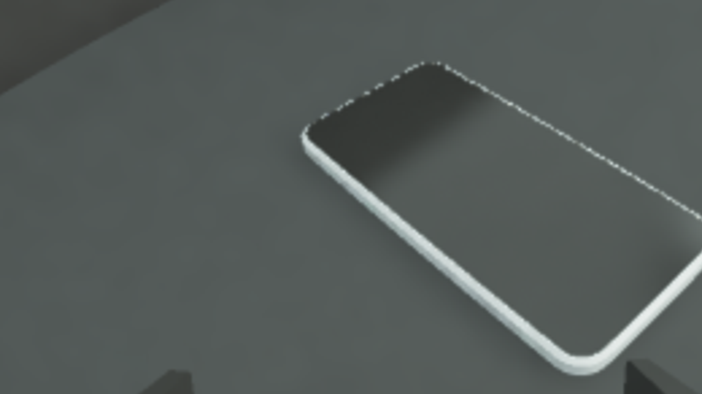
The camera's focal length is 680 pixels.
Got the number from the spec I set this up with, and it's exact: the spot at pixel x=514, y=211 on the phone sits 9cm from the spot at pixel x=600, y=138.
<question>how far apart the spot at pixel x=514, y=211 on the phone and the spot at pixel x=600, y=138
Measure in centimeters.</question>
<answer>9cm.</answer>
